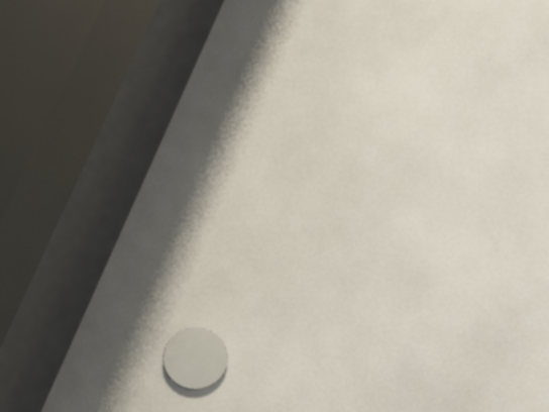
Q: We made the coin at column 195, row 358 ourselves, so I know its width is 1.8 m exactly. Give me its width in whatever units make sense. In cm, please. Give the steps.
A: 1.8 m can't be right, so I'll go by the picture.
Depth ≈ 52.9 cm
Endpoints: (162, 358), (227, 358)
Size in pixels = 227 − 162 = 65 px
Focal length ≈ 1860 px
Physical size = depth × size in pixels ÷ focal length = 52.9 × 65 ÷ 1860 = 1.8 cm
